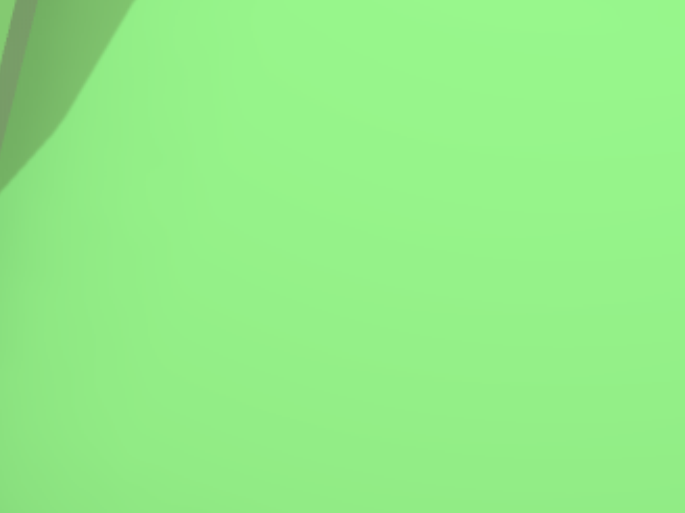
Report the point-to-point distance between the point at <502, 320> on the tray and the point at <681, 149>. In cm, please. 4.7
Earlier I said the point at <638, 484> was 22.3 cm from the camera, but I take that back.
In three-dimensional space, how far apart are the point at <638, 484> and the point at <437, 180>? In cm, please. 7.7
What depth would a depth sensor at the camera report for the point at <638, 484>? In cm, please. 23.3
